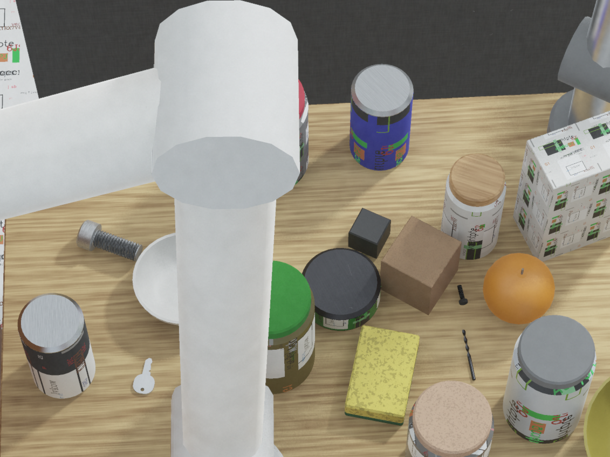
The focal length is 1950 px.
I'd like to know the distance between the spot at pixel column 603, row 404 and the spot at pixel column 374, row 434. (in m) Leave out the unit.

0.24

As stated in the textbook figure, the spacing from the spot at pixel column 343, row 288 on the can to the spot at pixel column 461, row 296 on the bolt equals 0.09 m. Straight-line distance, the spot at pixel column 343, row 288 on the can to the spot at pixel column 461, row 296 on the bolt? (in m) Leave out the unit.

0.09

